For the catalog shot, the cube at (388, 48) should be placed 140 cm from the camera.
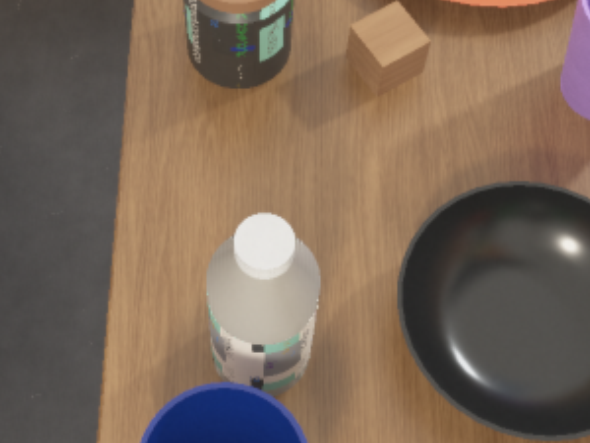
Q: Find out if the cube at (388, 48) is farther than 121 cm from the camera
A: no
